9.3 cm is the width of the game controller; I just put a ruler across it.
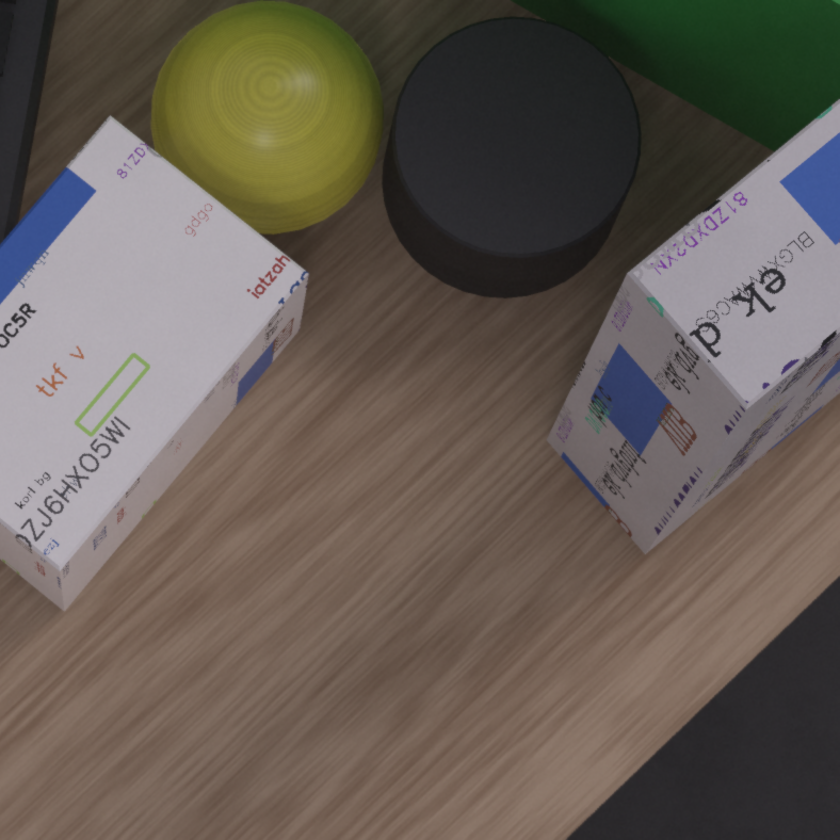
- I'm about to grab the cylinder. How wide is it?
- 5.8 cm
